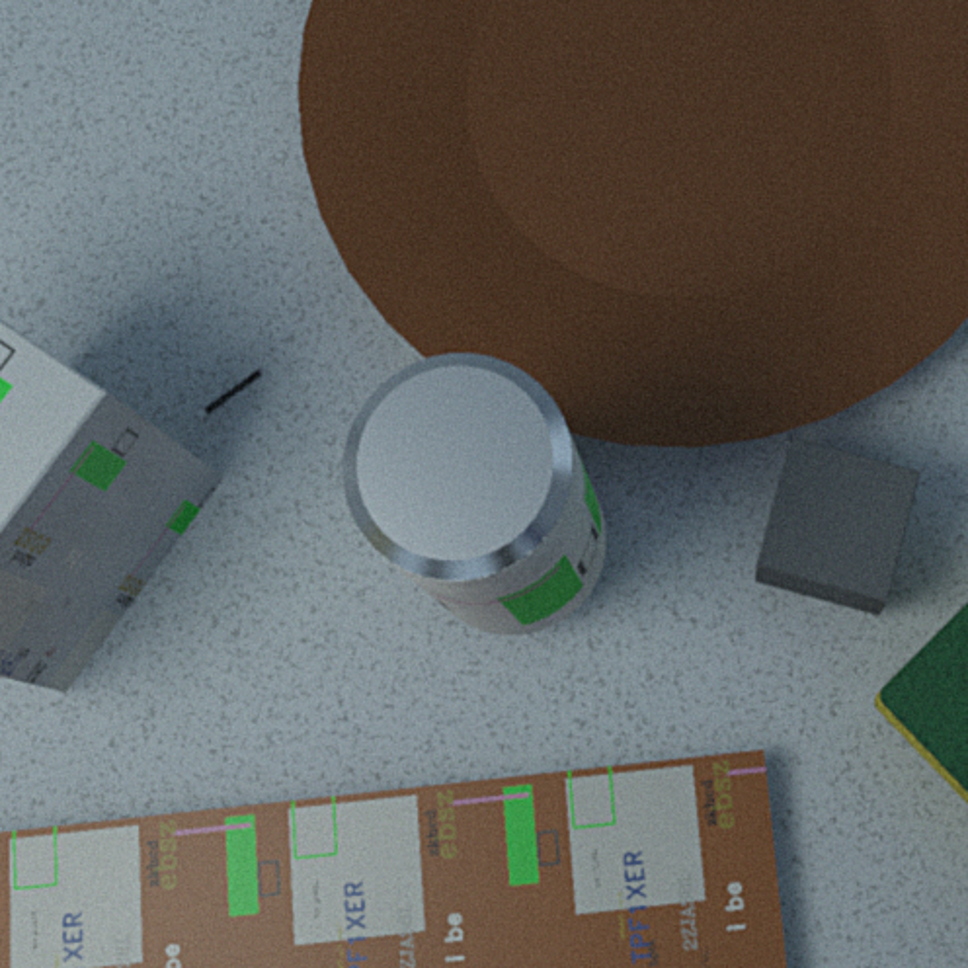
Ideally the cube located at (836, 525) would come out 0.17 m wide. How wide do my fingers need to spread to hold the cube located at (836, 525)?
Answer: ~0.037 m
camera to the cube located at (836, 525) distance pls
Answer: ~0.585 m
